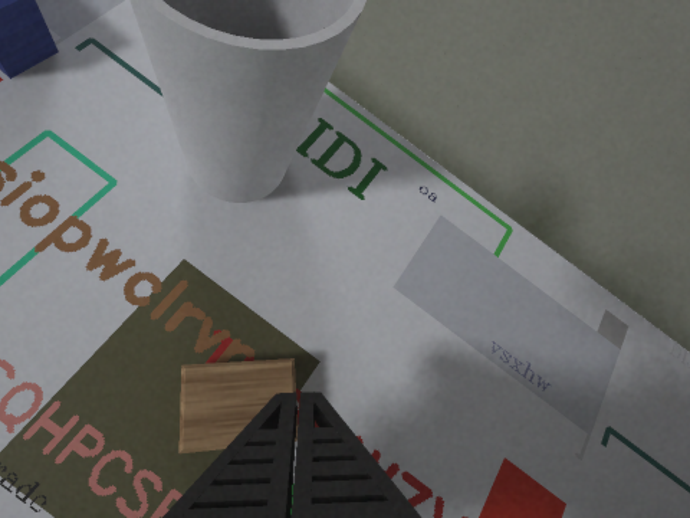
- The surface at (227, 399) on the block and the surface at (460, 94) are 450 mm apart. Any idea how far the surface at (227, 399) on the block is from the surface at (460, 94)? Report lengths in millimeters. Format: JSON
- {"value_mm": 450}
